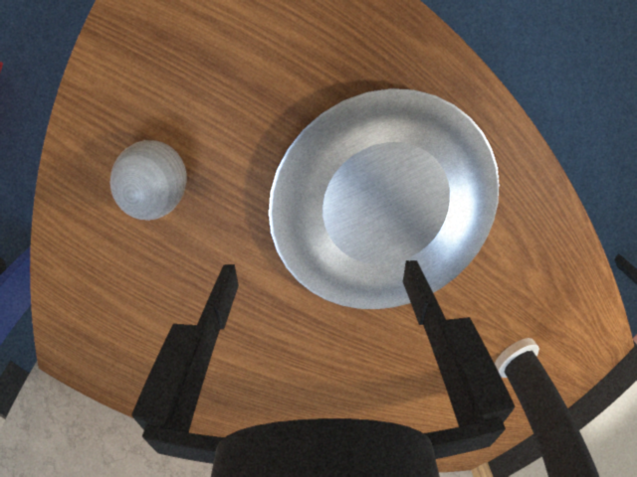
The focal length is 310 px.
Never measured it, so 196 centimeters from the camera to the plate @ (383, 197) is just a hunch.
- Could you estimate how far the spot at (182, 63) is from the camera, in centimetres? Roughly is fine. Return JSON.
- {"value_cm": 21}
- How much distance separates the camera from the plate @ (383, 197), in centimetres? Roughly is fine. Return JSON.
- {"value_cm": 28}
